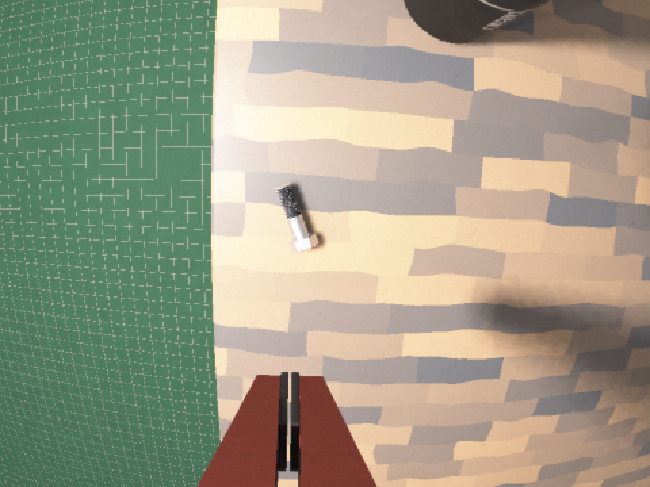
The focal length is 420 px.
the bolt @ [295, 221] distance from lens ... 21 cm.
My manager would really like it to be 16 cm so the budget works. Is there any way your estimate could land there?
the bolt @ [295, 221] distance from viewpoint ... 21 cm.
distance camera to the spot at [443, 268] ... 23 cm.
